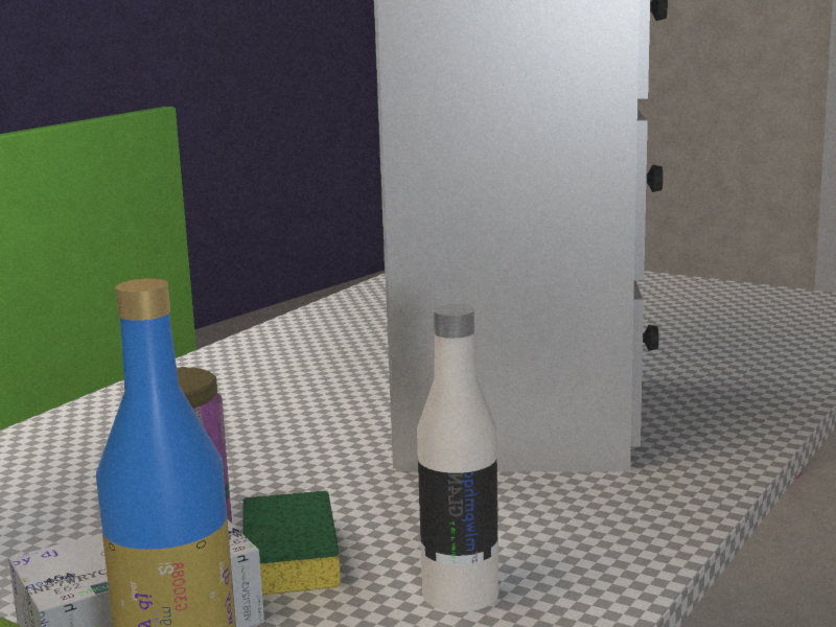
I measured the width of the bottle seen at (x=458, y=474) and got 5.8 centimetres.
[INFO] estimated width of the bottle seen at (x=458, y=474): 5.8 centimetres
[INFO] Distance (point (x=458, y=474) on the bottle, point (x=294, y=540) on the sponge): 16.3 centimetres
